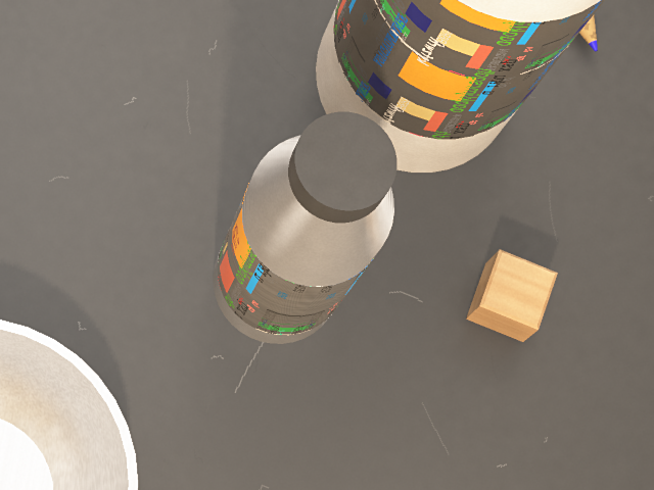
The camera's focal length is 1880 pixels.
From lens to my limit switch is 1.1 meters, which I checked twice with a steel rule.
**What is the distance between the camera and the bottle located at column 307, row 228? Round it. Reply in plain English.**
The camera is separated from the bottle located at column 307, row 228 by 0.56 meters.

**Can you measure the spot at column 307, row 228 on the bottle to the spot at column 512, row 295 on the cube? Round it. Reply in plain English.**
A string stretched from the spot at column 307, row 228 on the bottle to the spot at column 512, row 295 on the cube would measure 0.13 meters.

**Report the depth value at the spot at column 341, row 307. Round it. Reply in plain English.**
The spot at column 341, row 307 has a depth from the camera of 0.68 meters.

